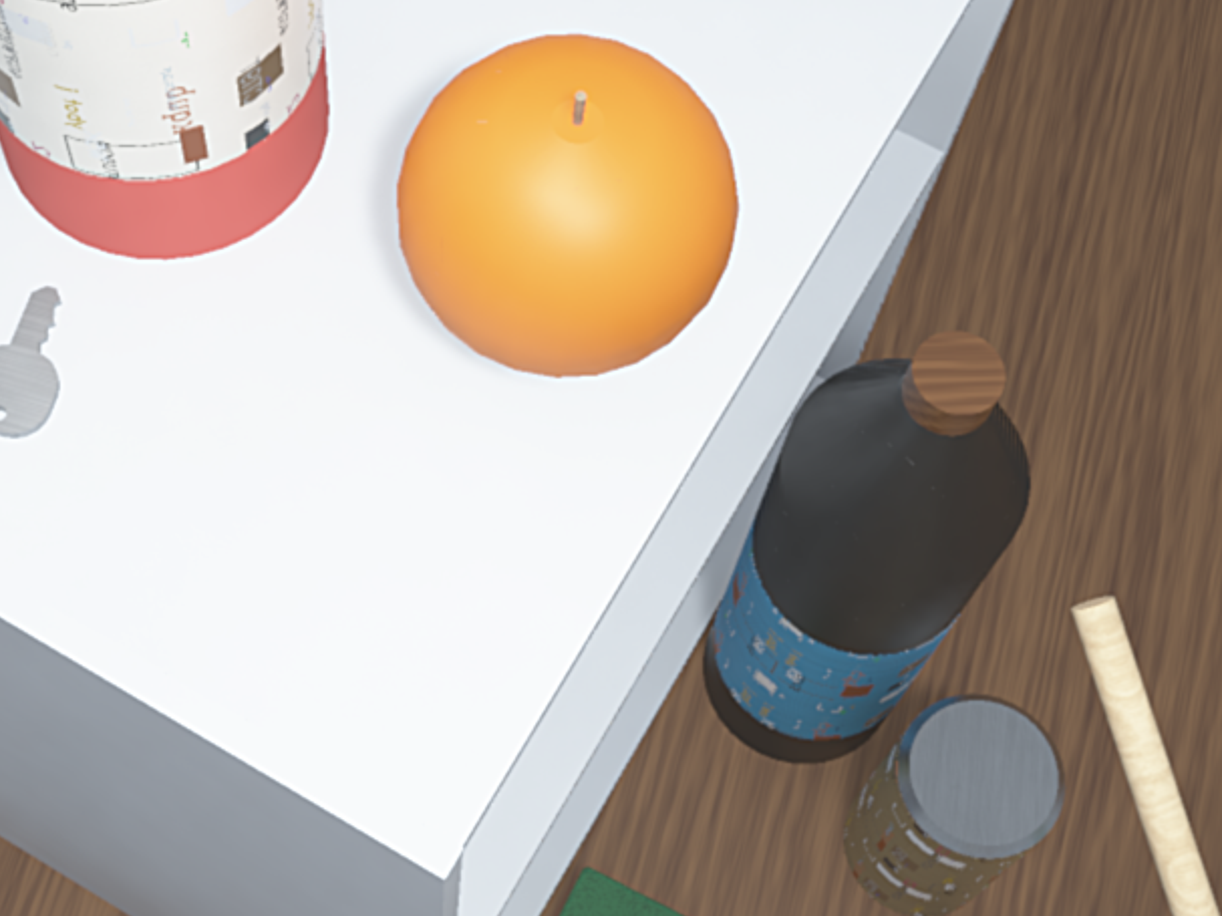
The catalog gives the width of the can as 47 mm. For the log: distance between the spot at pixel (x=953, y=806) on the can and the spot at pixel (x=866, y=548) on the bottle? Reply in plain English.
The segment joining the spot at pixel (x=953, y=806) on the can and the spot at pixel (x=866, y=548) on the bottle has a length of 110 mm.

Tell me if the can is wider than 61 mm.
nope

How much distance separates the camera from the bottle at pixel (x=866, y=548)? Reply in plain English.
Along the camera's viewing axis, the bottle at pixel (x=866, y=548) is 552 mm out.

